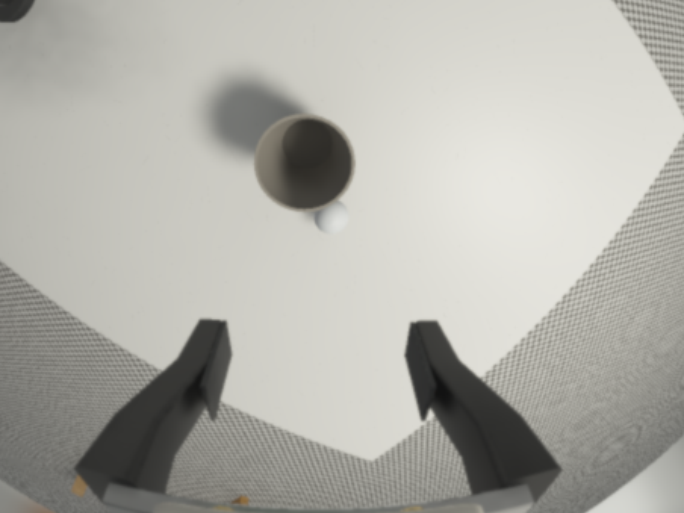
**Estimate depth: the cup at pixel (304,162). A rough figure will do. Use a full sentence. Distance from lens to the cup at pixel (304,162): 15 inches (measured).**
In camera coordinates, the cup at pixel (304,162) has a depth of 15 inches.

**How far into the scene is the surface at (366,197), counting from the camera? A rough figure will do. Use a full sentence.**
The range from the camera to the surface at (366,197) is 16 inches.

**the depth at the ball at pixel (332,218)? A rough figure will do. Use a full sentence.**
Measured from the camera, the ball at pixel (332,218) is 15 inches away.

